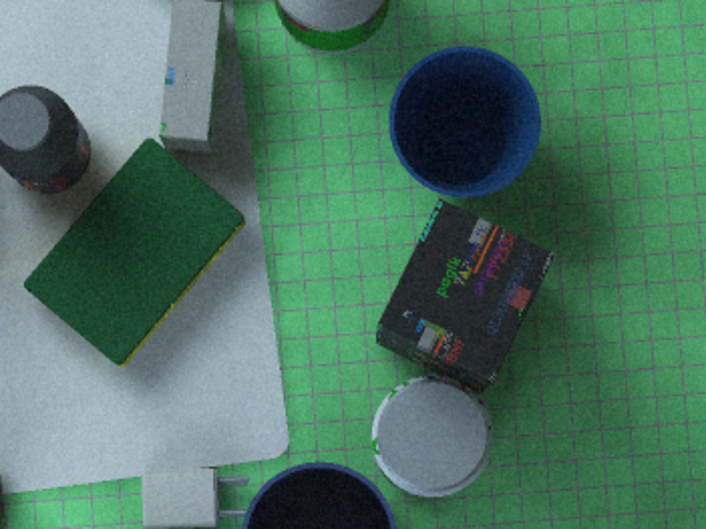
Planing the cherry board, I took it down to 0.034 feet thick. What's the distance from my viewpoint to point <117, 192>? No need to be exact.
approximately 6 feet
